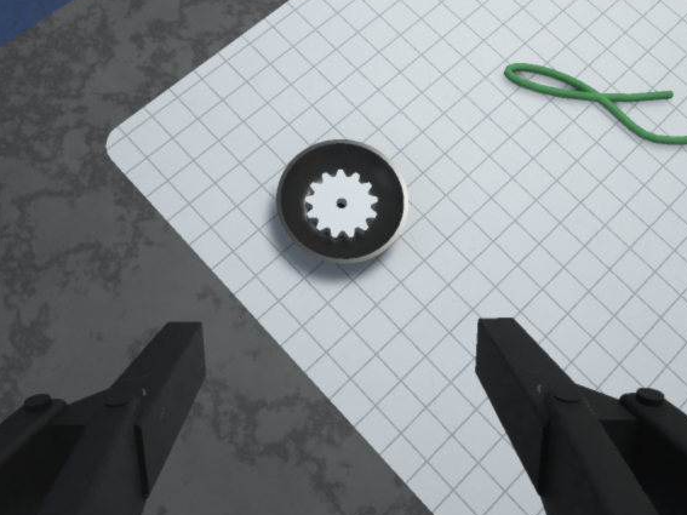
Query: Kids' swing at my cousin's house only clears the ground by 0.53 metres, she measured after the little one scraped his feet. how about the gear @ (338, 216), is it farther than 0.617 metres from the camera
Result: No.
